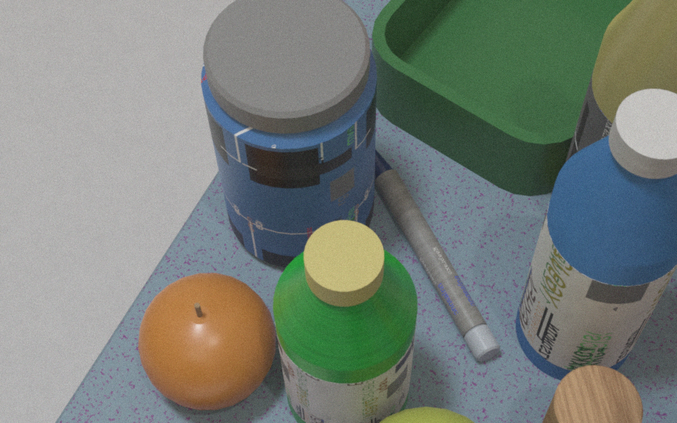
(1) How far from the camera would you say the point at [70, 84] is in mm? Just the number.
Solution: 1443
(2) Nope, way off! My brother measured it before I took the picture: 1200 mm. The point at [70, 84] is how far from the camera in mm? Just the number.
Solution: 1200
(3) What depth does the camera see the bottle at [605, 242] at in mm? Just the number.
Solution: 354
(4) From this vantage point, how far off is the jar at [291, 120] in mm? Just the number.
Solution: 378
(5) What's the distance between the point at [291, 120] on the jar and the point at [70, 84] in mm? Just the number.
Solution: 872
